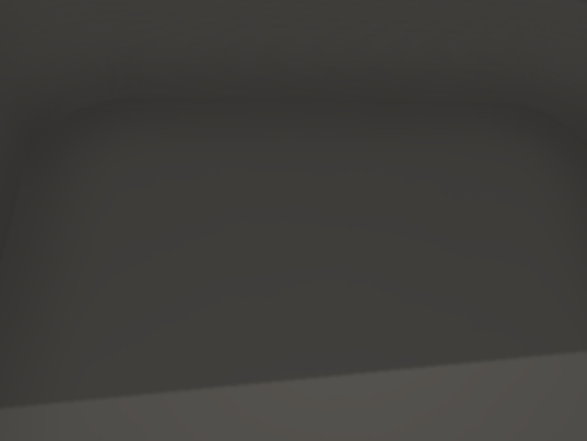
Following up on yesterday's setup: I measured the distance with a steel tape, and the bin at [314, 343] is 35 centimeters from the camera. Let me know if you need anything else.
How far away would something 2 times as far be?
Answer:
70 centimeters
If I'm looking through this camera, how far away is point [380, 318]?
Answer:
35.8 centimeters
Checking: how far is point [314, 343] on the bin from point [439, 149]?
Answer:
17.4 centimeters
